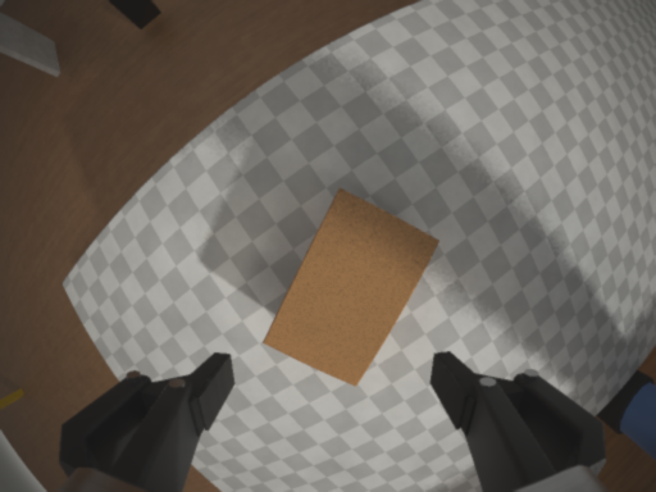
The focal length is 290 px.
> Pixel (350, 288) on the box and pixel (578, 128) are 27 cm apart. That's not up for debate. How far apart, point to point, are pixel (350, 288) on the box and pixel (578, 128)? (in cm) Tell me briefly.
I get 27 cm.
